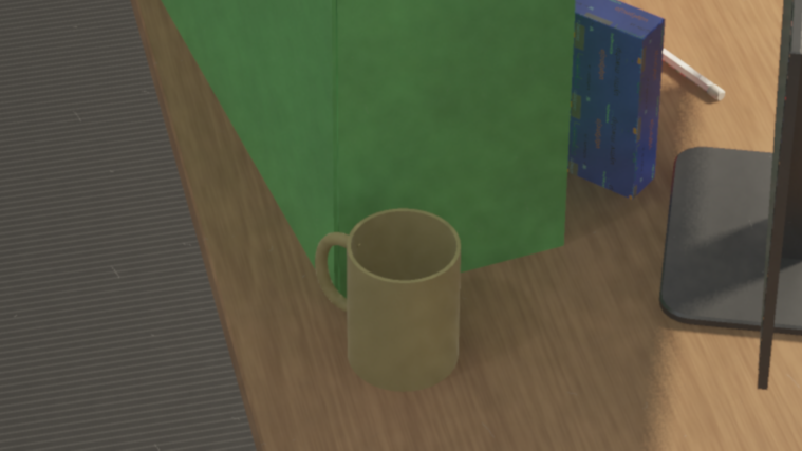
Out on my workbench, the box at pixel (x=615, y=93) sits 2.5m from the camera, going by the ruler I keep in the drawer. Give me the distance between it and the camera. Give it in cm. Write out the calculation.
Distance from the camera = 250.0 cm (as stated)
No estimate is needed, so the answer is 250.0 cm.
